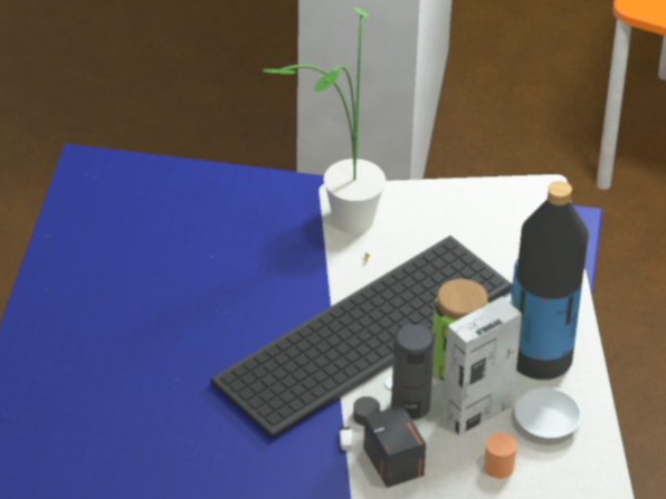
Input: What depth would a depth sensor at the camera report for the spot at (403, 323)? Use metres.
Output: 3.34 m
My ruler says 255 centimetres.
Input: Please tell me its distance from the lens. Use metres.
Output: 2.55 m
